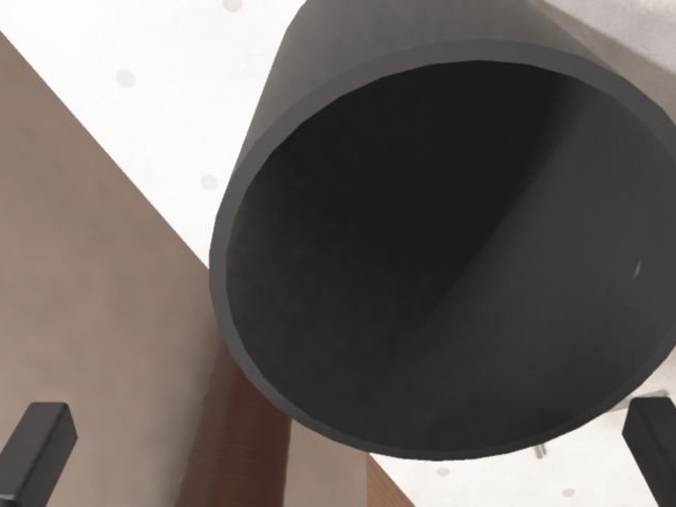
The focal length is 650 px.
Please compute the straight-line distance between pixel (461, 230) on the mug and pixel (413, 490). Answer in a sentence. The straight-line distance between pixel (461, 230) on the mug and pixel (413, 490) is 0.151 meters.
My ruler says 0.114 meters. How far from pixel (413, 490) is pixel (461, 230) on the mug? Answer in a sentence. In the real scene, pixel (461, 230) on the mug and pixel (413, 490) are separated by 0.114 meters, point to point.
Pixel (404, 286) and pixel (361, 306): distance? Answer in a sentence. The distance from pixel (404, 286) to pixel (361, 306) is 0.014 meters.
